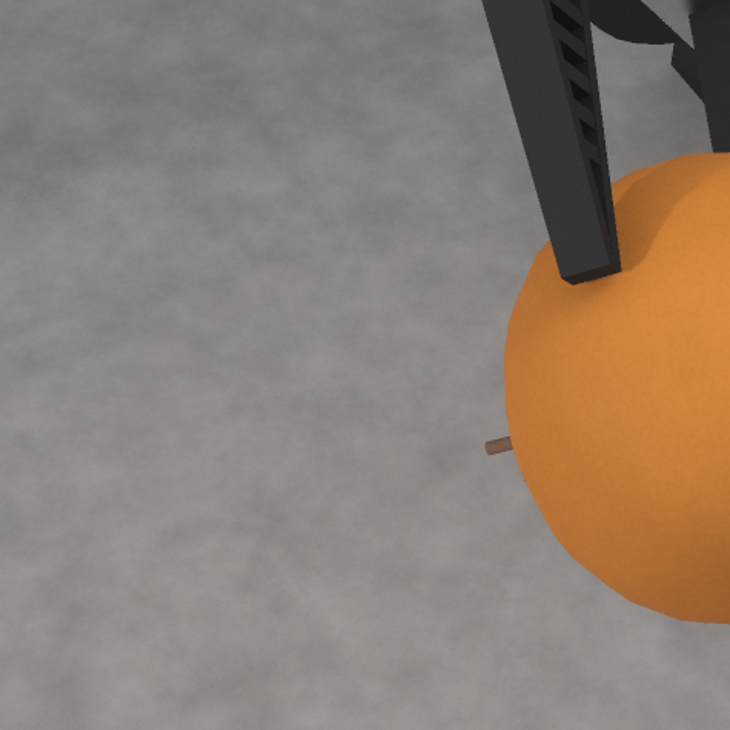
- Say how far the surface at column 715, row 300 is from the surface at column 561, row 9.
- 53 millimetres
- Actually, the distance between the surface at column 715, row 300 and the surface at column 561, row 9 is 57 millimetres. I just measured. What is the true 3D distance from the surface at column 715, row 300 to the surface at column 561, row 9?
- 57 millimetres
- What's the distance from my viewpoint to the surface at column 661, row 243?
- 354 millimetres
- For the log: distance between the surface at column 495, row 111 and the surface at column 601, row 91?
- 110 millimetres
